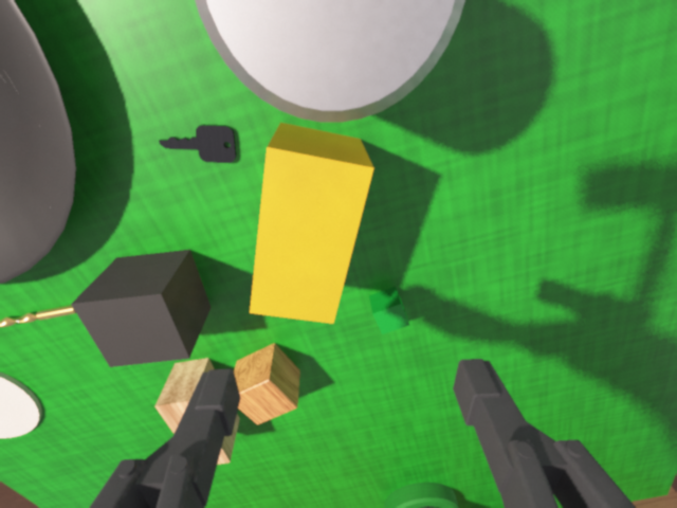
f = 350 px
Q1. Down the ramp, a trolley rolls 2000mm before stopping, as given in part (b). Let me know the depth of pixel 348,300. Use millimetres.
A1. 278mm

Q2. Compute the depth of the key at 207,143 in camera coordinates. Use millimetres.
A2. 210mm

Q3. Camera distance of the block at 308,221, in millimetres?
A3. 174mm

